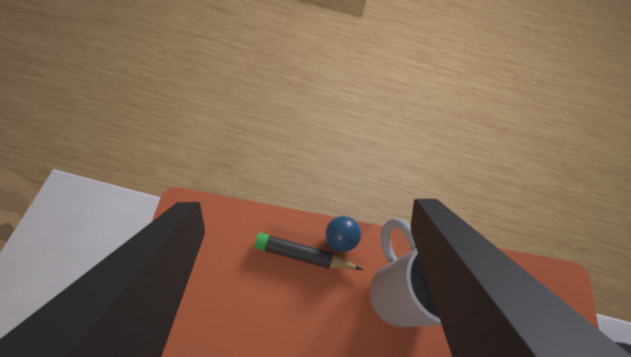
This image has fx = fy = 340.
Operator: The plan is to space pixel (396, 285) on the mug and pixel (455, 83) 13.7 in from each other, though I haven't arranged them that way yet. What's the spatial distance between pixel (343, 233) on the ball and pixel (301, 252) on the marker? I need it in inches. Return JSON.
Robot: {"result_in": 2}
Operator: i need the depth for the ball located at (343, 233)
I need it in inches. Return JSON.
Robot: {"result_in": 14.2}
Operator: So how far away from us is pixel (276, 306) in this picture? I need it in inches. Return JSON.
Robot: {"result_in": 14.2}
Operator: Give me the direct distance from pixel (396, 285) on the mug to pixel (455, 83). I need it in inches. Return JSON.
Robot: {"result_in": 62.1}
